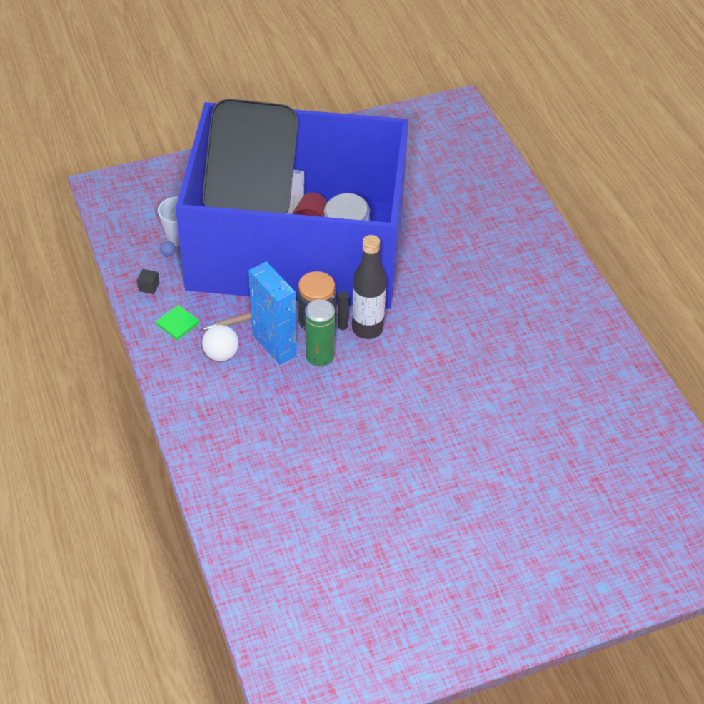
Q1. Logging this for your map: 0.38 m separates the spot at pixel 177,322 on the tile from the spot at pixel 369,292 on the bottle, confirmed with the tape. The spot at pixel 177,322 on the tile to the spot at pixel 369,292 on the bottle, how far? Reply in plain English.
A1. I get 0.38 m.

